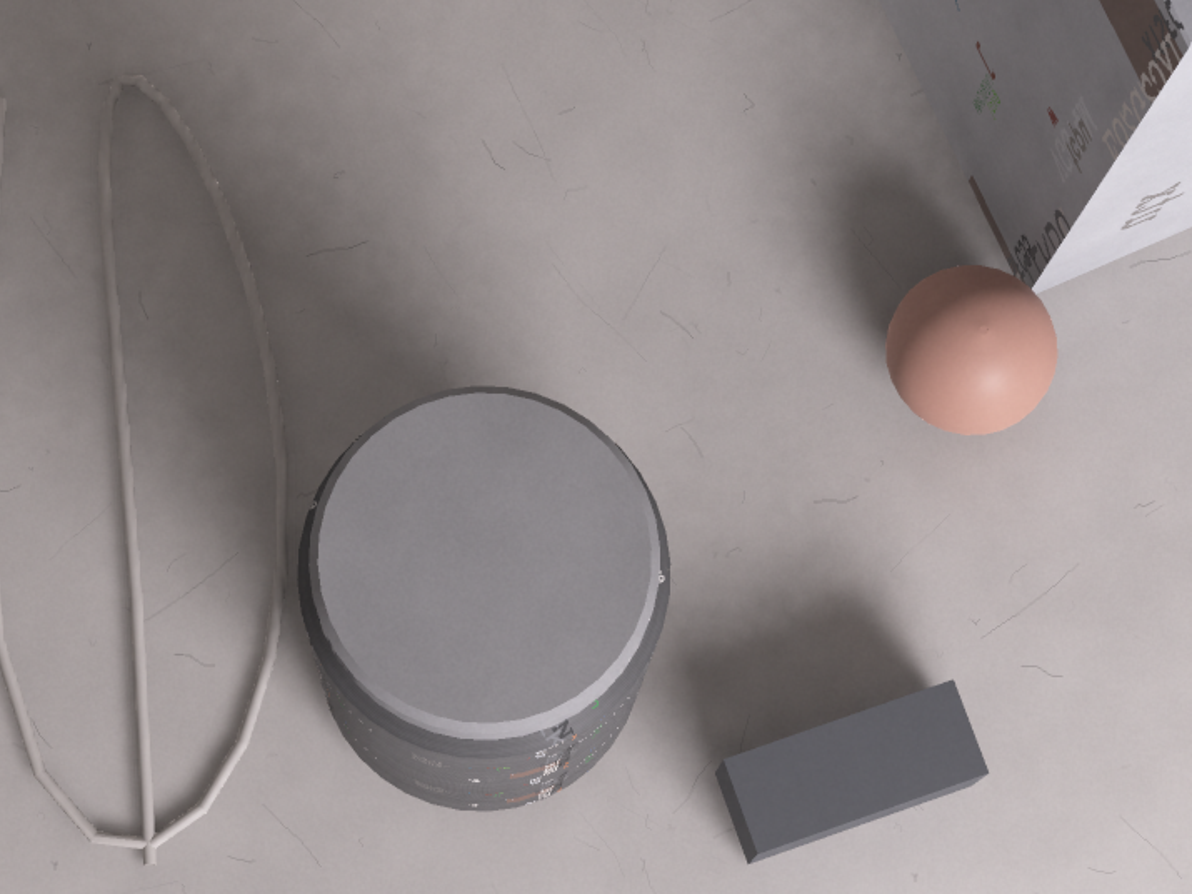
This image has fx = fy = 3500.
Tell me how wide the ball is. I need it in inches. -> 1.6 inches
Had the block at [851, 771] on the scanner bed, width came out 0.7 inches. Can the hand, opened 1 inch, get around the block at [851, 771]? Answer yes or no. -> yes
